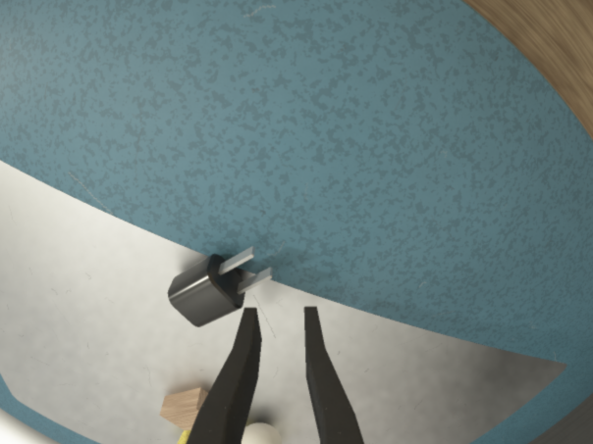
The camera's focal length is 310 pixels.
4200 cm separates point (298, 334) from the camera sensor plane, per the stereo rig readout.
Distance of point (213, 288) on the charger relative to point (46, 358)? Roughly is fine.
About 21 cm.
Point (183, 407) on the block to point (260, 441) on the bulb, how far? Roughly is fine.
Close to 6 cm.
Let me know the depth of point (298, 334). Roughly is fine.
Roughly 16 cm. The 4200 cm figure must have the wrong number or unit.
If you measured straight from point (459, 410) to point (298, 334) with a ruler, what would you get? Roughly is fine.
Approximately 20 cm.
